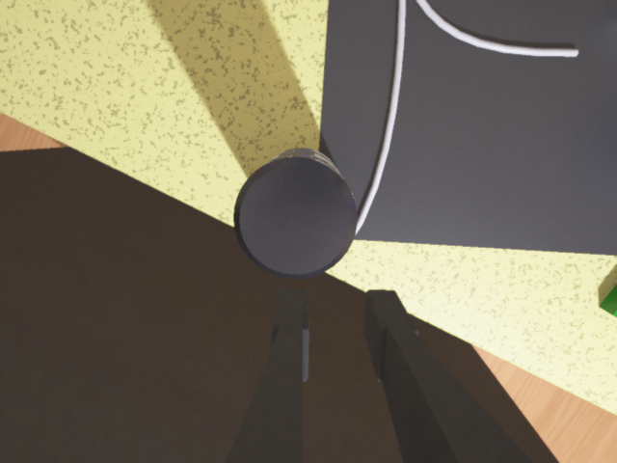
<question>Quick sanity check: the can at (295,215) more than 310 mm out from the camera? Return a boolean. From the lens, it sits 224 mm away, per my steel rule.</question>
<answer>False.</answer>
